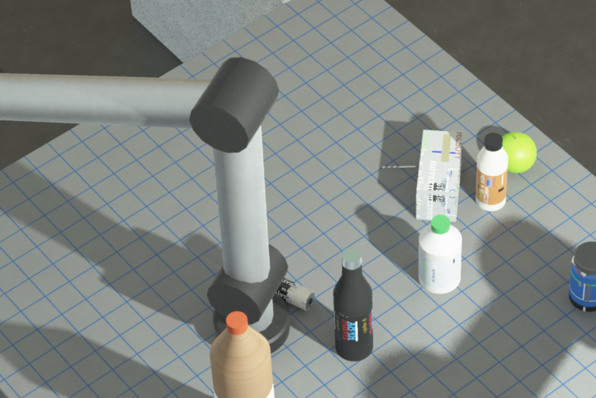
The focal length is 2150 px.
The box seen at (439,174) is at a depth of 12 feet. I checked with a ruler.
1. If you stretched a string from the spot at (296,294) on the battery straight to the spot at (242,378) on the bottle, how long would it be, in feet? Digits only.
1.3
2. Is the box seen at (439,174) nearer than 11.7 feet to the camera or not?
no
